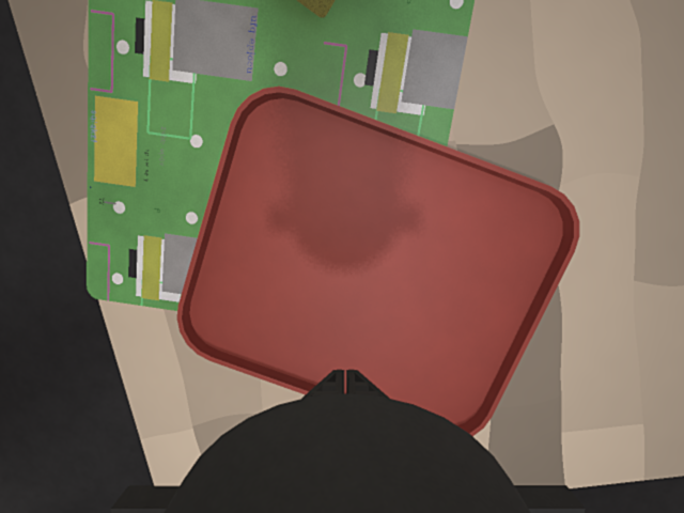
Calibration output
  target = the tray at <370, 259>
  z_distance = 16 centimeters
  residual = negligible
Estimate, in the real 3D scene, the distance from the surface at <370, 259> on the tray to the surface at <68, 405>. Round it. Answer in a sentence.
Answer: It comes to 90 centimeters.
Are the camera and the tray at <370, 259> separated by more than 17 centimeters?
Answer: no
